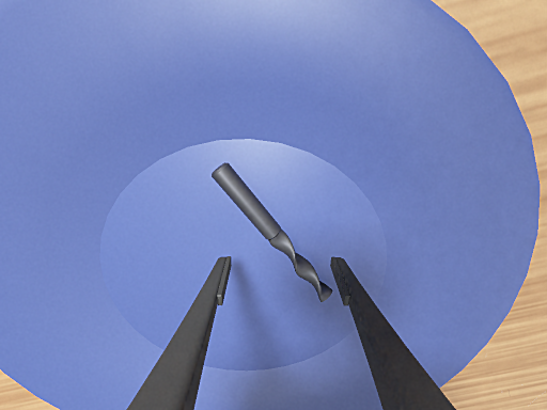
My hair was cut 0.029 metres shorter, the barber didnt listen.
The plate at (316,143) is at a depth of 0.09 metres.
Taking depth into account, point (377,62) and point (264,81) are 0.03 metres apart.
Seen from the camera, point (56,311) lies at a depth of 0.12 metres.
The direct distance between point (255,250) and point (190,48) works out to 0.08 metres.
